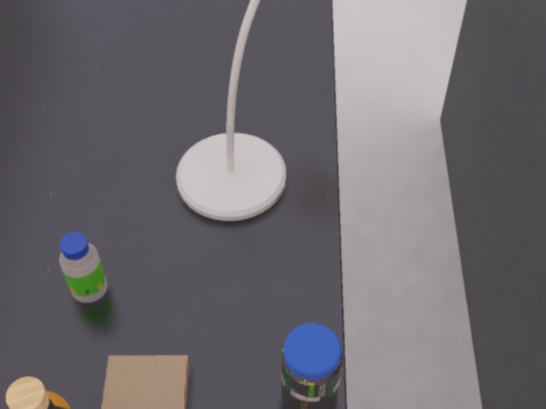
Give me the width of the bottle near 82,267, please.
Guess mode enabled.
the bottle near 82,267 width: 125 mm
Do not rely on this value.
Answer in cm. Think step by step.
Distance from the camera ≈ 90.5 cm
Endpoints: (64, 273), (100, 260)
Size in the image = √((100 - 64)² + (273 - 260)²) = 38 px
Focal length ≈ 790 px
Physical size = distance from the camera · size in the image / focal length = 90.5 · 38 / 790 = 4.4 cm
